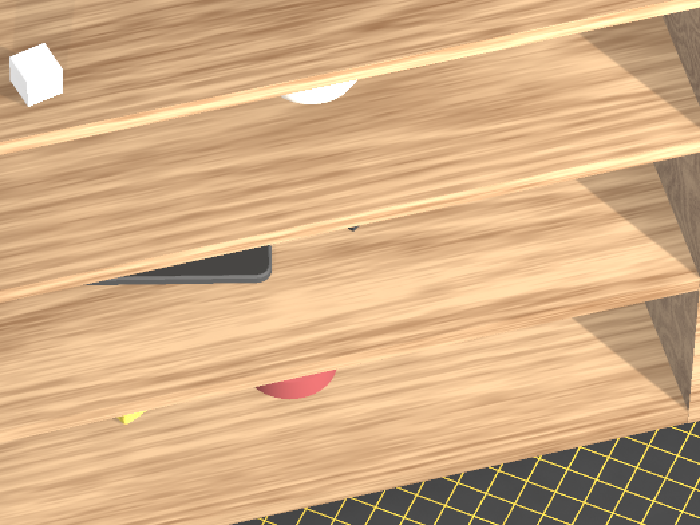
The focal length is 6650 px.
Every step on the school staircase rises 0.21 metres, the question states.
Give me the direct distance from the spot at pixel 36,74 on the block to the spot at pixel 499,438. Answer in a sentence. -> The vector from the spot at pixel 36,74 on the block to the spot at pixel 499,438 has a length of 0.56 metres.
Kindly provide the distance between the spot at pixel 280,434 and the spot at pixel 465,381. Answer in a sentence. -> From the spot at pixel 280,434 to the spot at pixel 465,381 it is 0.13 metres.
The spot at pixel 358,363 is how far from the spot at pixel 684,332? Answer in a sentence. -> The segment joining the spot at pixel 684,332 and the spot at pixel 358,363 has a length of 0.25 metres.
